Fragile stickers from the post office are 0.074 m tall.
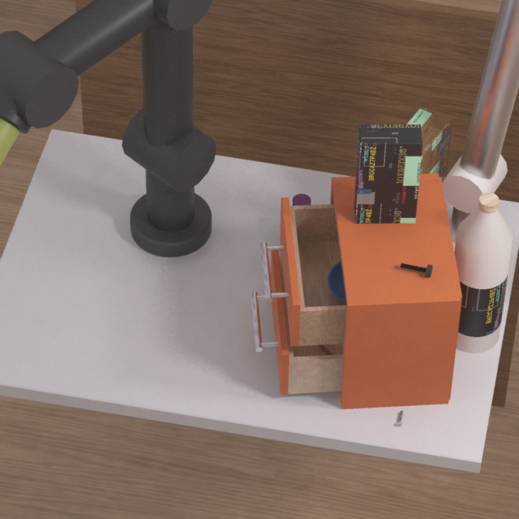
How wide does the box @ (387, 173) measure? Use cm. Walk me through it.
Distance ~ 338.5 cm
Edges: (356, 172), (419, 176)
Apparent size = sqrt((419 - 356)**2 + (176 - 172)**2) = 63 px
Focal length ~ 2240 px
Physical size = distance * apparent size / focal length = 338.5 * 63 / 2240 = 9.5 cm
